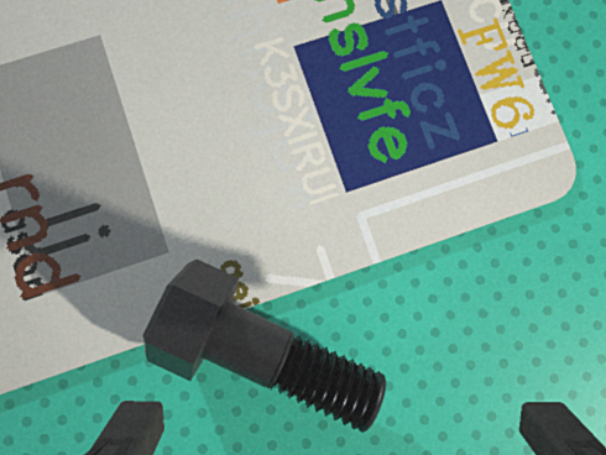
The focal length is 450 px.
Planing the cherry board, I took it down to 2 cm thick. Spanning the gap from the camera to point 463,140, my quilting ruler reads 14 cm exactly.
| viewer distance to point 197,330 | 10.6 cm |
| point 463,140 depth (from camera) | 14 cm |
